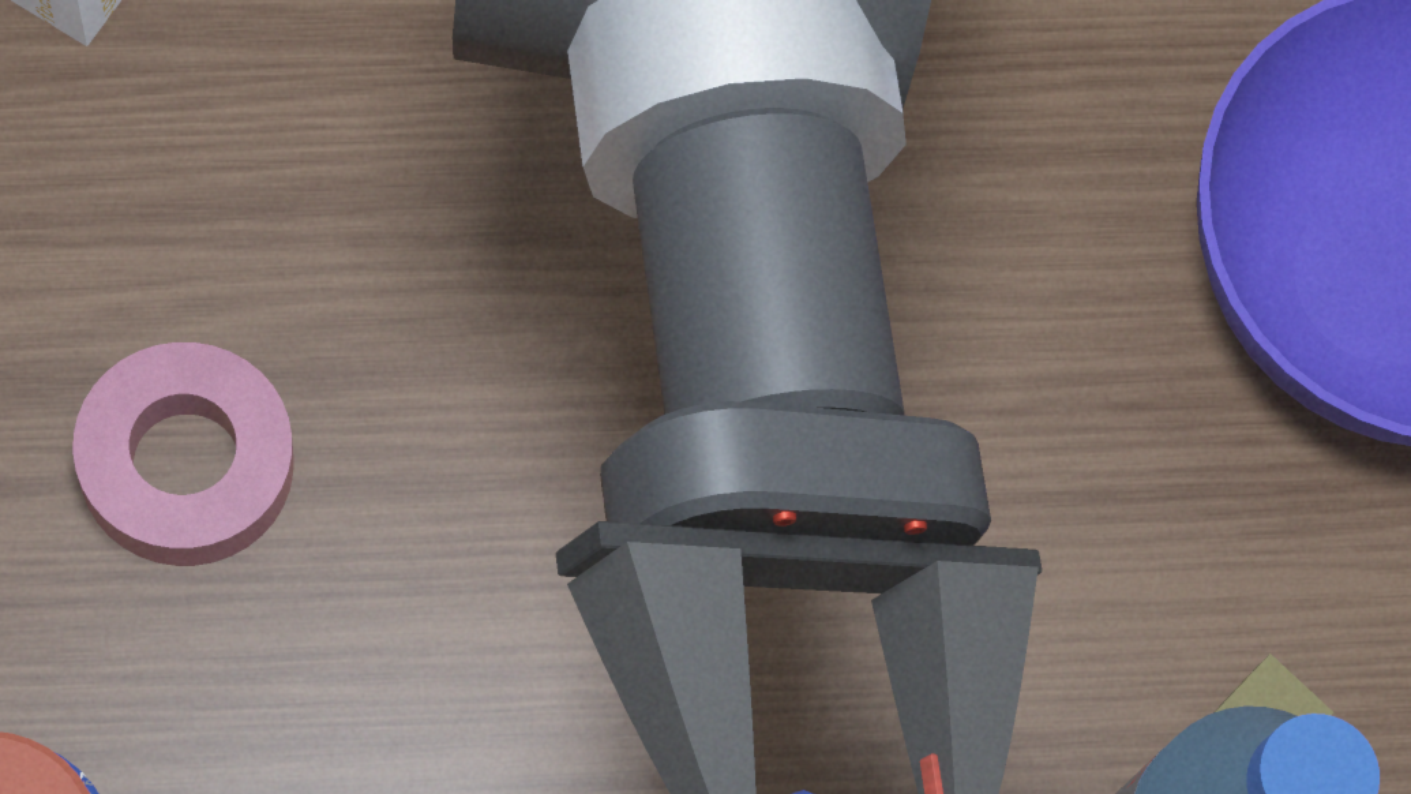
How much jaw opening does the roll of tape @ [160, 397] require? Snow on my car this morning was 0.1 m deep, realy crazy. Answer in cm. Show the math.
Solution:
Distance: about 94.0 cm
Edges: (74, 454), (292, 454)
Size in pixels = 292 - 74 = 218 px
Focal length: about 3140 px
True size = distance * size in pixels / focal length = 94.0 * 218 / 3140 = 6.5 cm
